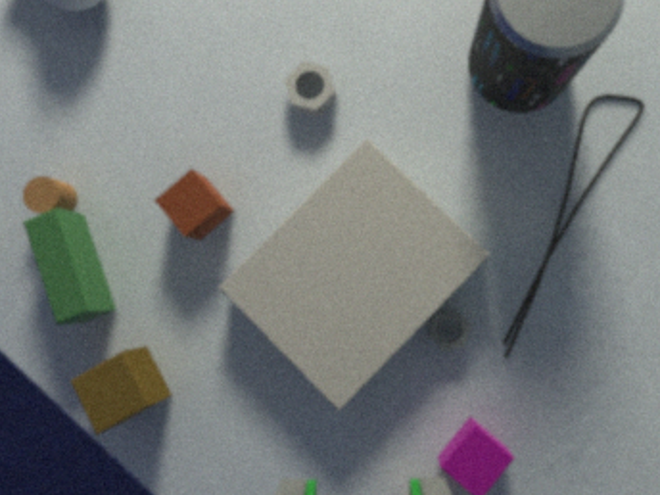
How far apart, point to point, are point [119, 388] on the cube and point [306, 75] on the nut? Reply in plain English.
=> I'd say 246 mm.
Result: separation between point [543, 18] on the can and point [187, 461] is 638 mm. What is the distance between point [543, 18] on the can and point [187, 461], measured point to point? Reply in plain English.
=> I'll go with the given 638 mm.
